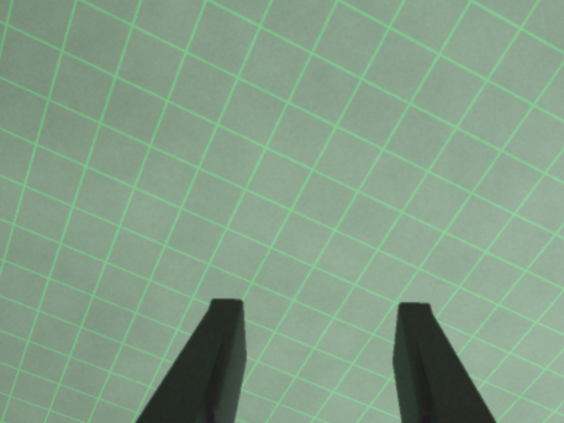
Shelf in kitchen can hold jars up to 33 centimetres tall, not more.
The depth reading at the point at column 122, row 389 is 20 centimetres.
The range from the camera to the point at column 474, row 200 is 15 centimetres.
